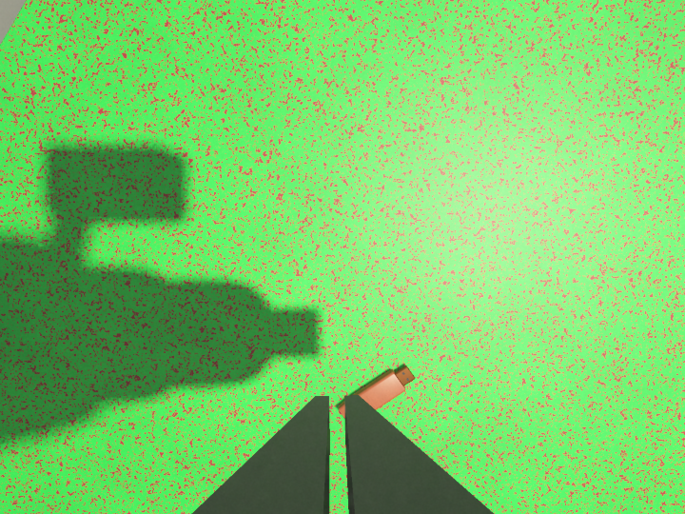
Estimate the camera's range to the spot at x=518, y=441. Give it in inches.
8.6 in
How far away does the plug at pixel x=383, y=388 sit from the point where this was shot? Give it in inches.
8.3 in
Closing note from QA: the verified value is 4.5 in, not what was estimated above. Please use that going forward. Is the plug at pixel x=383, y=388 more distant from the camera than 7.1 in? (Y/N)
N
